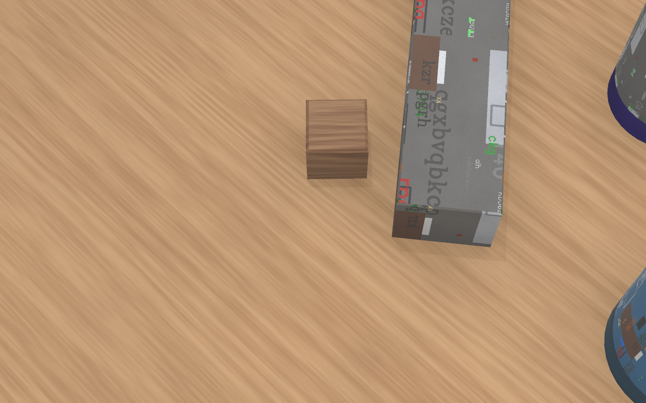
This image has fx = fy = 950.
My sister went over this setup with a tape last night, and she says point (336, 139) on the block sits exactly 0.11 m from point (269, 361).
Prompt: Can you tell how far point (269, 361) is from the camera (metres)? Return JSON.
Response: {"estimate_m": 0.441}

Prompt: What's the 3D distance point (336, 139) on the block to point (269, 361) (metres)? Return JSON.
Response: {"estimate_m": 0.11}

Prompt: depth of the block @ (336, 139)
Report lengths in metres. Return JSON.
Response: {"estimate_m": 0.458}

